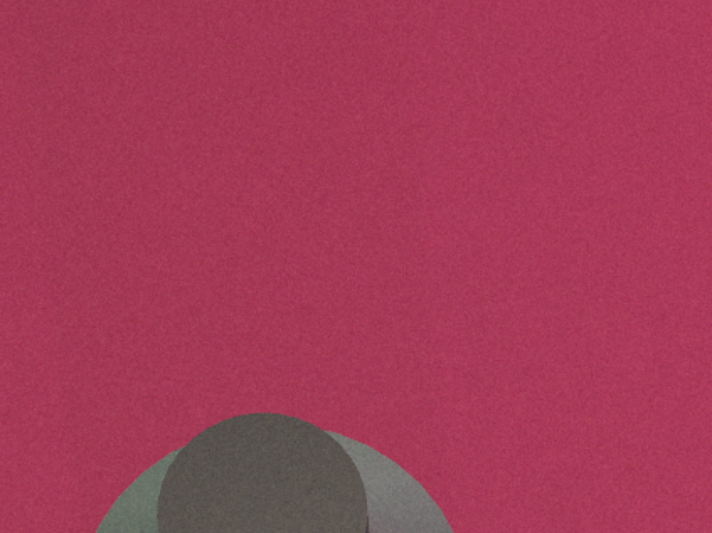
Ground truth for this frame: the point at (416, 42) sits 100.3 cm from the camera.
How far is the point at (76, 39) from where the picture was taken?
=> 100.4 cm
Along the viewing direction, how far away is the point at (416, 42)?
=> 100.3 cm
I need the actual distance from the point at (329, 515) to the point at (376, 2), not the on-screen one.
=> 21.8 cm
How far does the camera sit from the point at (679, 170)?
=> 99.4 cm
